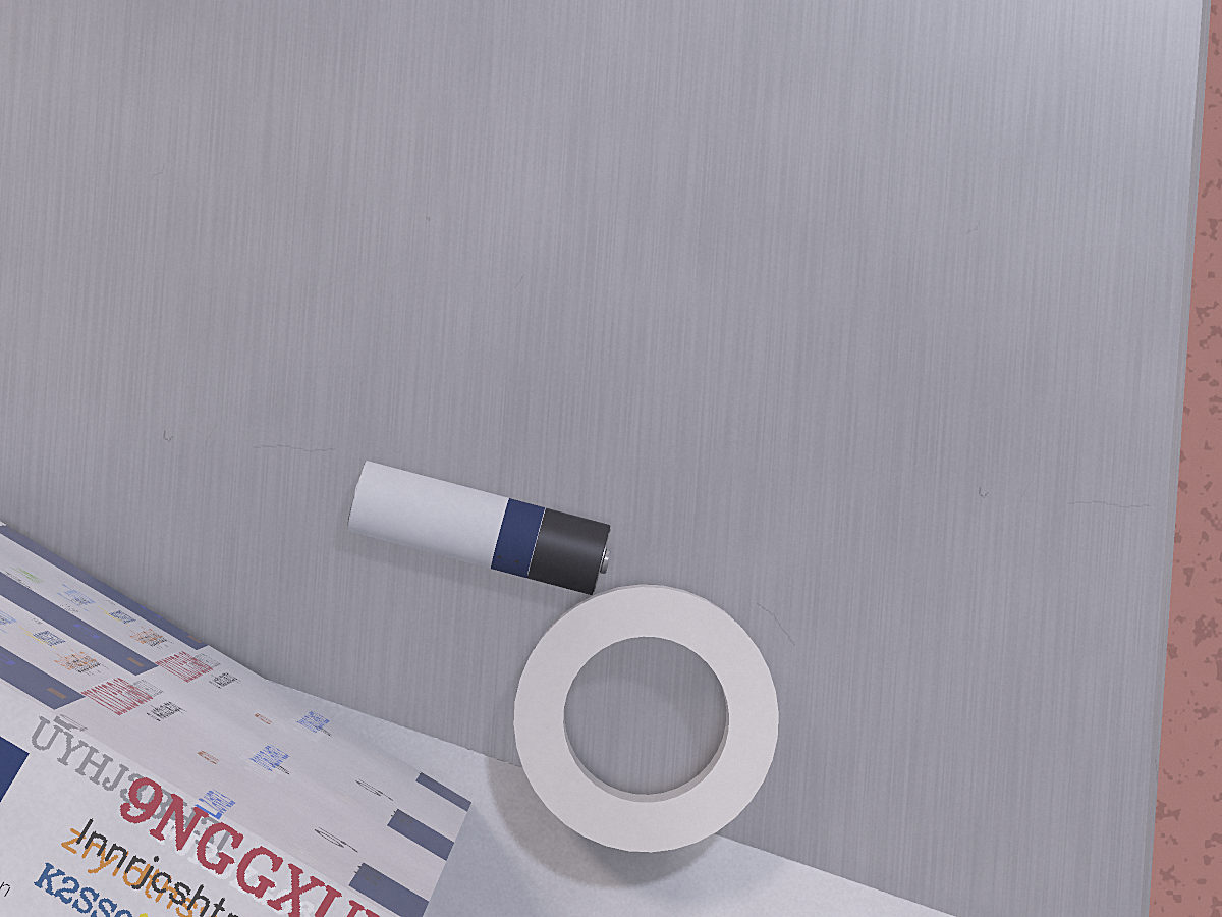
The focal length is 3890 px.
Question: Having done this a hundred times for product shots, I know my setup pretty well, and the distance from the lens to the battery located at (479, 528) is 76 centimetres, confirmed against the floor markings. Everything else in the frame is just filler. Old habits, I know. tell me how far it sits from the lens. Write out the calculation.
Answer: Distance ≈ 76.0 cm (from the question)
No estimate is needed, so the answer is 76.0 cm.
